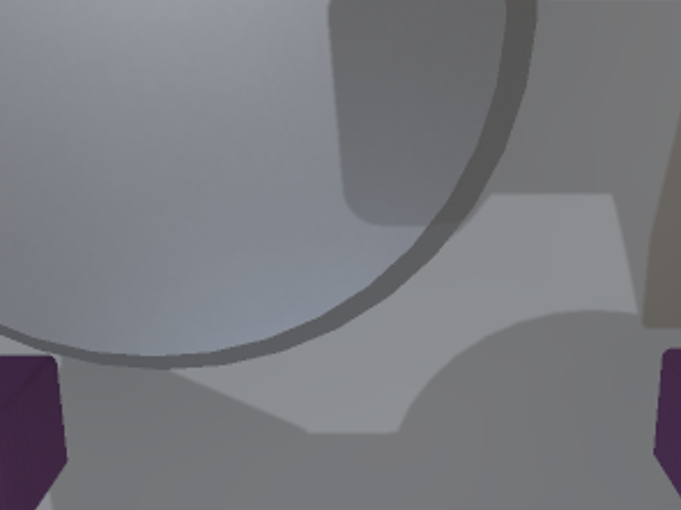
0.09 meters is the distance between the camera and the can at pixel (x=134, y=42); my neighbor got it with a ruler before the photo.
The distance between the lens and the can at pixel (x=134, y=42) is 0.09 meters.
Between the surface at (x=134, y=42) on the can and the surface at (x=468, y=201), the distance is 0.04 meters.
